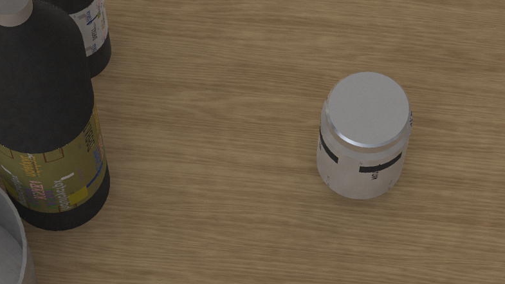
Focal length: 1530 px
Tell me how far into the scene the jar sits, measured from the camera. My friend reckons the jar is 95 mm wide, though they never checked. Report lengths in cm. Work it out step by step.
Actual span ≈ 7.3 cm
Endpoints: (319, 130), (408, 140)
Span in the image = √((408 - 319)² + (140 - 130)²) = 90 px
Distance = focal length × actual span / span in the image = 1530 × 7.3 / 90 = 124.1 cm
